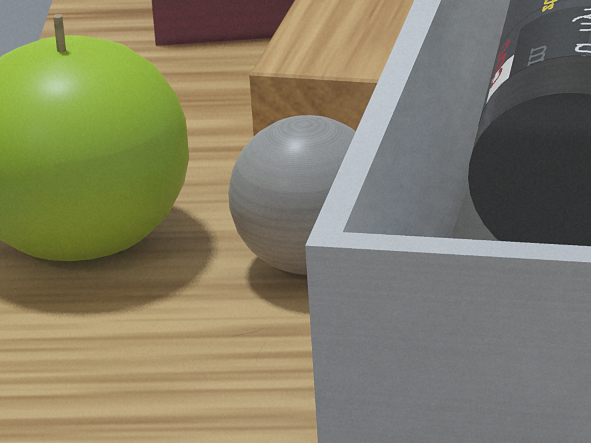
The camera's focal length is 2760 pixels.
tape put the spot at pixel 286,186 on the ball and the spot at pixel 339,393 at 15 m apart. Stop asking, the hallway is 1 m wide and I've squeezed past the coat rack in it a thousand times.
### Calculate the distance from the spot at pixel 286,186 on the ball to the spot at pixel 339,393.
That 15 m doesn't fit this picture. I'd estimate 0.109 m.

